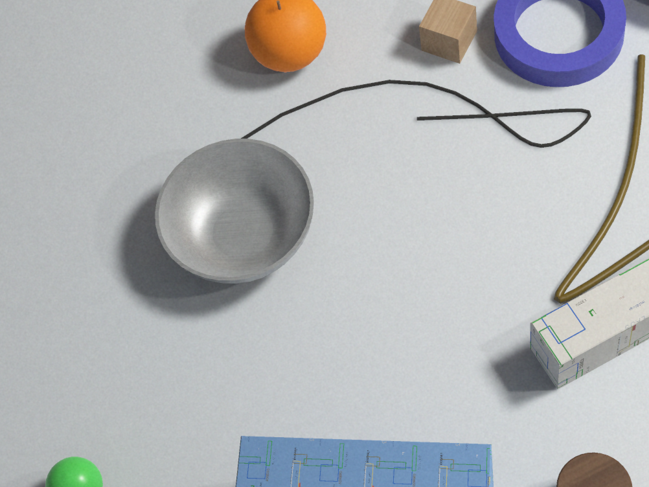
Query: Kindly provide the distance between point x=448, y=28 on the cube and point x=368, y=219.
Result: 17.8 cm
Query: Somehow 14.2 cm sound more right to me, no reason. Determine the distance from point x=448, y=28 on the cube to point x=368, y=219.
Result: 17.8 cm
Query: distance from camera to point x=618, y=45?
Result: 120 cm
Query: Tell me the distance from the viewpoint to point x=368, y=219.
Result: 117.4 cm
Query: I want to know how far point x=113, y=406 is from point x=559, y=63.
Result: 46.2 cm
